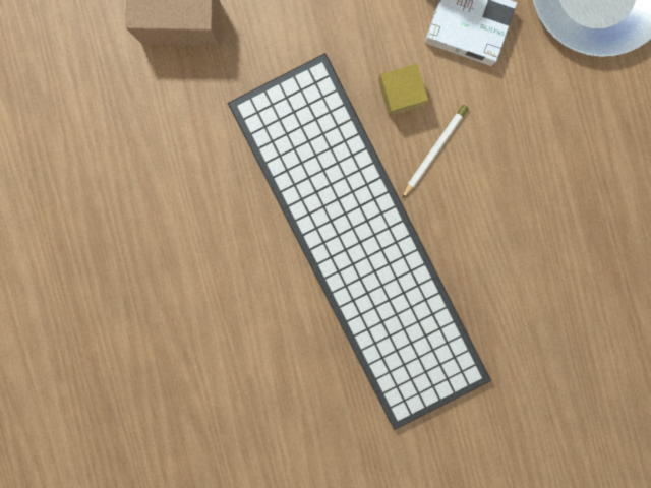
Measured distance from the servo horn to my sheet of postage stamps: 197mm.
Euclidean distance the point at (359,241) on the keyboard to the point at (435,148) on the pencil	142mm
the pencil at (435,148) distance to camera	931mm
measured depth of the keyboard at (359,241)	927mm
